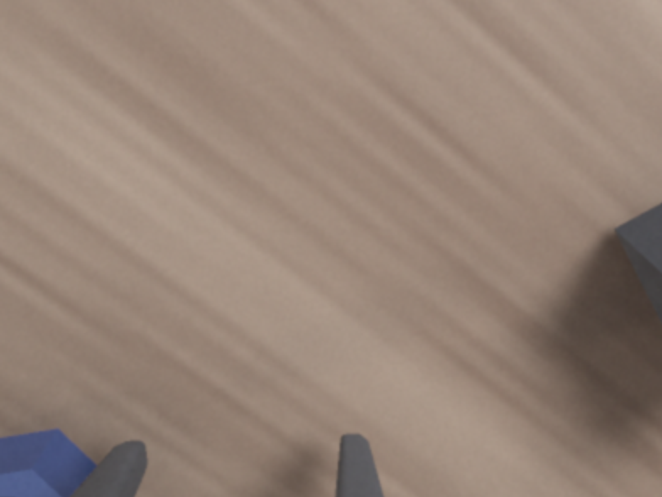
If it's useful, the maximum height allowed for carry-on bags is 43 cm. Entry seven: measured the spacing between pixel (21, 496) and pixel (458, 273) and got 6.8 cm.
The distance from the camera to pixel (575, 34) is 10.1 cm.
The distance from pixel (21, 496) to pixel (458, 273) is 6.8 cm.
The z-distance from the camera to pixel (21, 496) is 11.4 cm.
